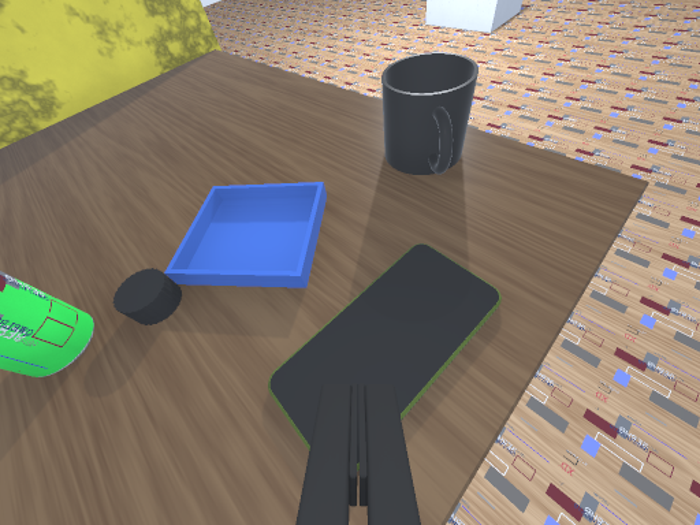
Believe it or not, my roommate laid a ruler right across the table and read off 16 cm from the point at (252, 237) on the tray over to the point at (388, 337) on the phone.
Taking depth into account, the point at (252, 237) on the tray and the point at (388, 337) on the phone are 16 cm apart.
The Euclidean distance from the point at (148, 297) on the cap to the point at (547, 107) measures 181 cm.
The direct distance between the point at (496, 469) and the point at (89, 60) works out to 113 cm.
